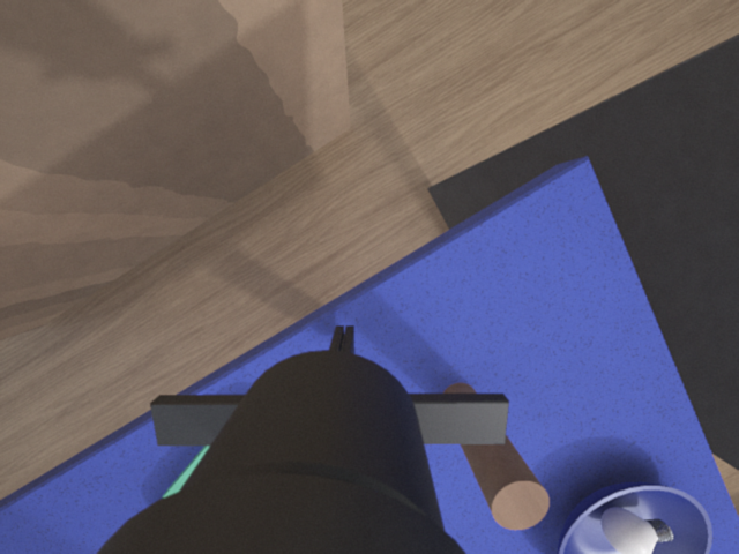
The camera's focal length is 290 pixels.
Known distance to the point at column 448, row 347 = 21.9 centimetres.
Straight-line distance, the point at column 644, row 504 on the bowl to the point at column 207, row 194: 112.6 centimetres.
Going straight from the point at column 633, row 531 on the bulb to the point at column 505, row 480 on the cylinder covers 18.4 centimetres.
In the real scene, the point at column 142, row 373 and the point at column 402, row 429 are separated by 164.3 centimetres, point to point.
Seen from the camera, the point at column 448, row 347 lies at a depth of 21.9 centimetres.
